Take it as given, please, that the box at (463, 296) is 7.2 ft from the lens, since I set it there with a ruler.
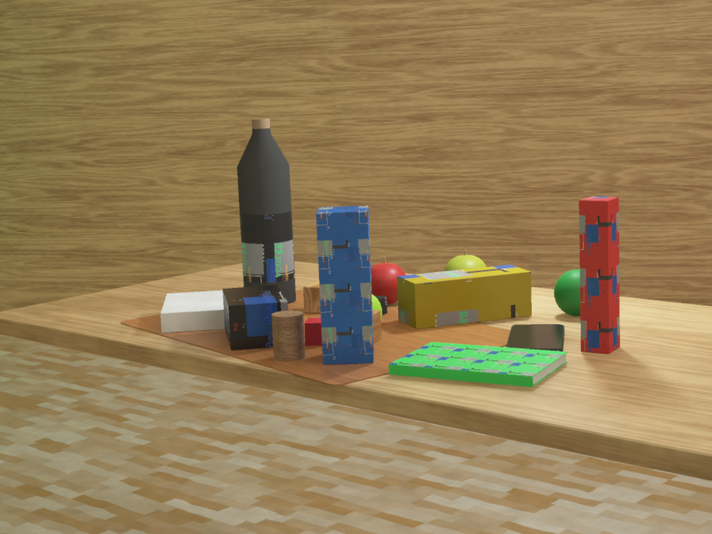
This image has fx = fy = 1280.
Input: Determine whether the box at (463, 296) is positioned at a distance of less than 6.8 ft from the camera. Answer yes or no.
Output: no
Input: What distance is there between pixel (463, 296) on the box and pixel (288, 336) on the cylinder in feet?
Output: 1.2
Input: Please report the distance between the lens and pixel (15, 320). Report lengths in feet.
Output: 7.9
